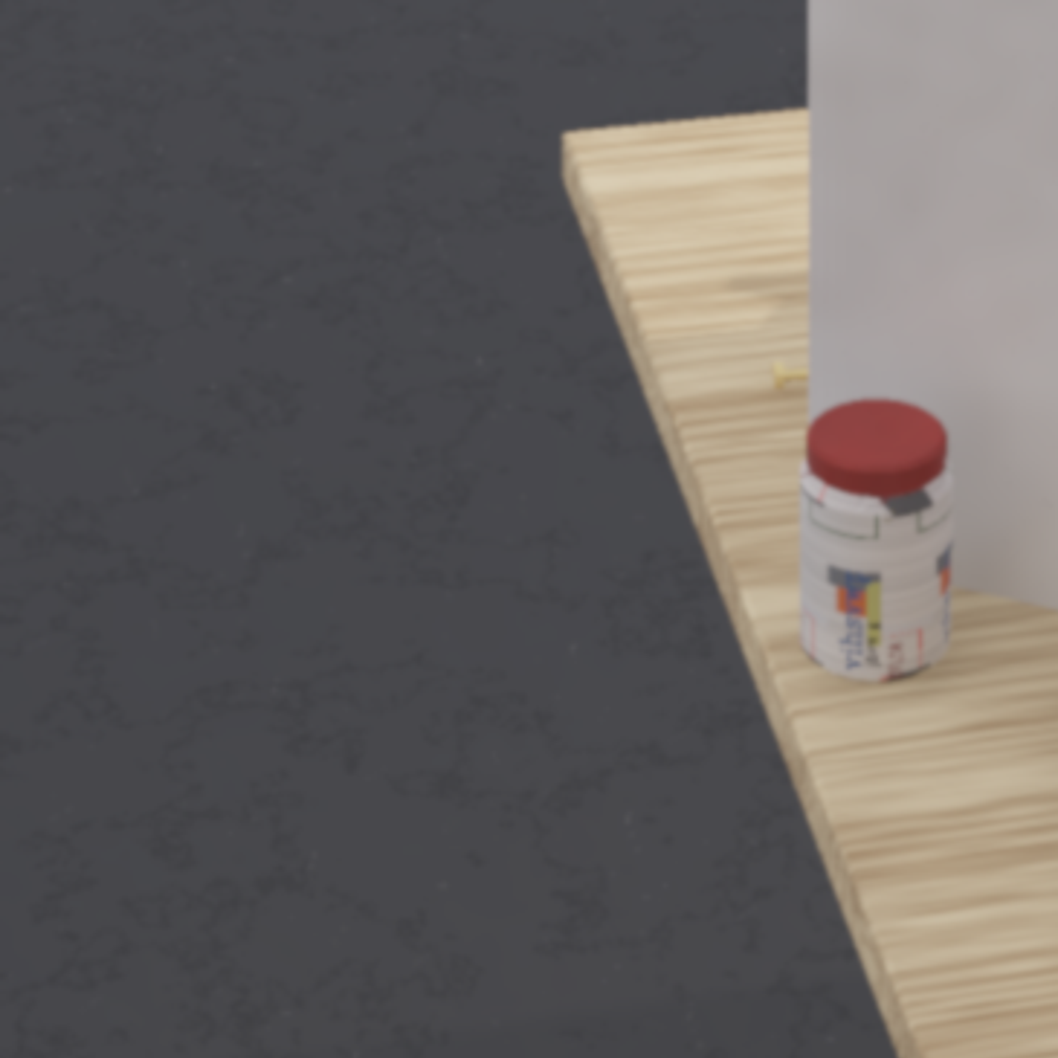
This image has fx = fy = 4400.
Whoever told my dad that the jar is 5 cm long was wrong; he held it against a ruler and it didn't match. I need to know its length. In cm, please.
Approx. 12 cm.

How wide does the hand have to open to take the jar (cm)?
Approx. 6 cm.

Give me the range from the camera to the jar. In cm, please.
Approx. 177 cm.

